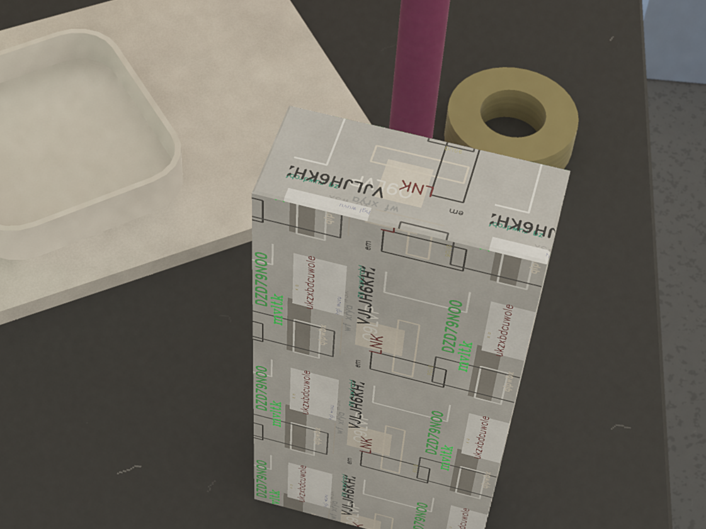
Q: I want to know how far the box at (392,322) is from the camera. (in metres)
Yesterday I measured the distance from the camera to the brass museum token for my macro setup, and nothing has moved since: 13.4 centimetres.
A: about 0.496 metres
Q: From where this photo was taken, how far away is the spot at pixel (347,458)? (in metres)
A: about 0.569 metres
